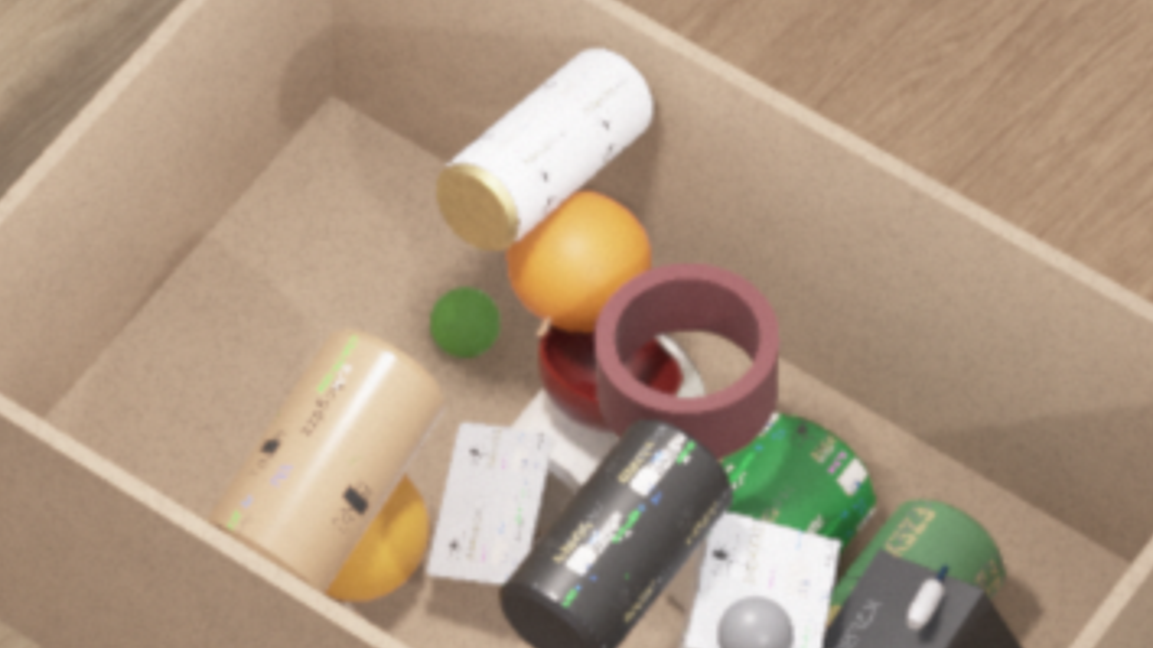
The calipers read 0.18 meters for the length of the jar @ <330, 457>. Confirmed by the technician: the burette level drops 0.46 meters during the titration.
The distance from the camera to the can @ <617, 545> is 3.64 meters.
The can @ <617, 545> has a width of 0.09 meters.
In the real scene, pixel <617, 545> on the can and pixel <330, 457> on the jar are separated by 0.24 meters, point to point.
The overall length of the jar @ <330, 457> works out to 0.18 meters.
